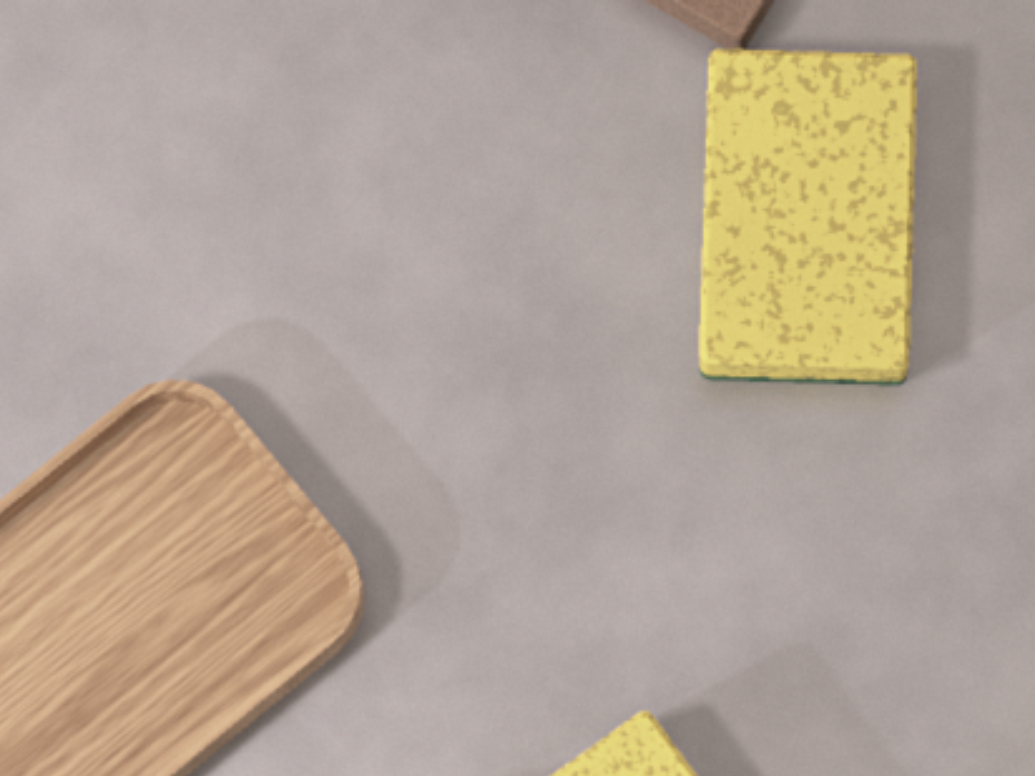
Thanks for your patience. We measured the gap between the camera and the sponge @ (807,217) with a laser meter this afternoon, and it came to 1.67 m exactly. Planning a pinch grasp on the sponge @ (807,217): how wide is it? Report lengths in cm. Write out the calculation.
Depth ≈ 167.0 cm (your figure)
Endpoints: (705, 214), (914, 220)
Apparent span = √((914 − 705)² + (220 − 214)²) = 209 px
Focal length ≈ 5140 px
Physical span = depth × apparent span ÷ focal length = 167.0 × 209 ÷ 5140 = 6.8 cm
